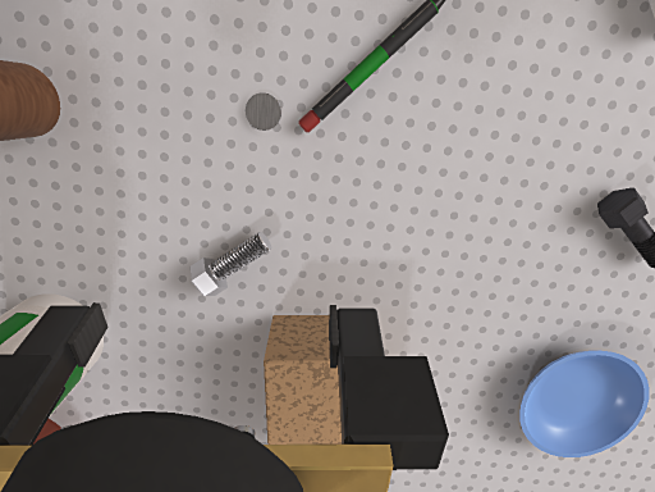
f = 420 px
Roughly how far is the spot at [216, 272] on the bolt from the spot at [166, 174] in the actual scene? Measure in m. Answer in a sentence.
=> My estimate is 0.058 m.
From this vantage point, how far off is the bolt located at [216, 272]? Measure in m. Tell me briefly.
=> Around 0.229 m.
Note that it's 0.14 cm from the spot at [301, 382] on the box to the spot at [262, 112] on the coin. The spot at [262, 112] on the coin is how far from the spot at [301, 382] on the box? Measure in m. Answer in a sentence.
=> Roughly 0.137 m. The 0.14 cm figure must have the wrong number or unit.
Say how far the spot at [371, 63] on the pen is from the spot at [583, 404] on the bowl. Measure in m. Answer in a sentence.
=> My estimate is 0.249 m.
